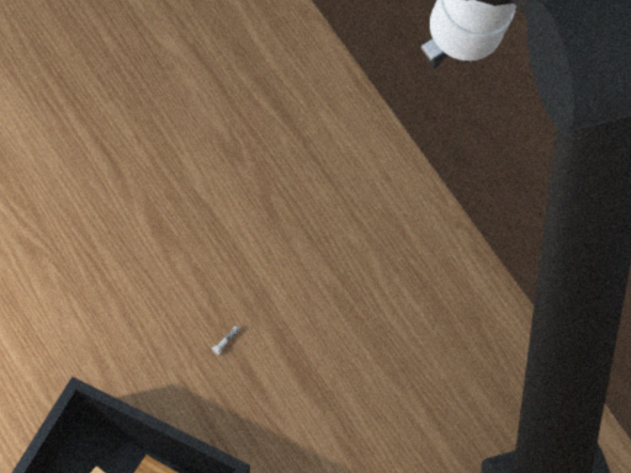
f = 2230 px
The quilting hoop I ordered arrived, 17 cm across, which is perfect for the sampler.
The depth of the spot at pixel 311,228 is 237 cm.
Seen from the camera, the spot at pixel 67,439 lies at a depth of 224 cm.
